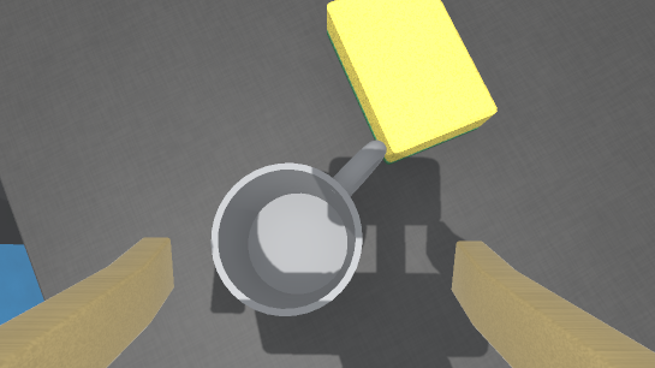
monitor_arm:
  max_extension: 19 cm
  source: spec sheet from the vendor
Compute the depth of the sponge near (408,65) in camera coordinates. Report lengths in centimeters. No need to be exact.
The sponge near (408,65) sits about 24 cm away.
